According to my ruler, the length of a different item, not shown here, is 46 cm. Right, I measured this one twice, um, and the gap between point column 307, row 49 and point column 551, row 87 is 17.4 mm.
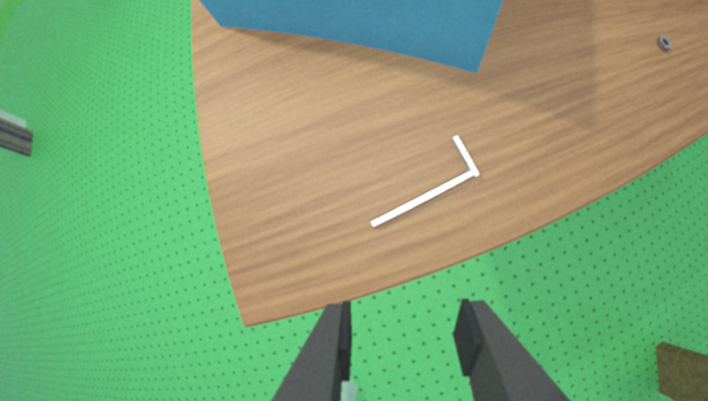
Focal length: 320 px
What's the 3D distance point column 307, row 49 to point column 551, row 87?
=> That 17.4 mm doesn't fit this picture. I'd estimate 17.4 cm.
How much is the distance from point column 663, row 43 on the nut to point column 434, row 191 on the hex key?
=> 25.2 cm
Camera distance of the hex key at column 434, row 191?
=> 17.9 cm
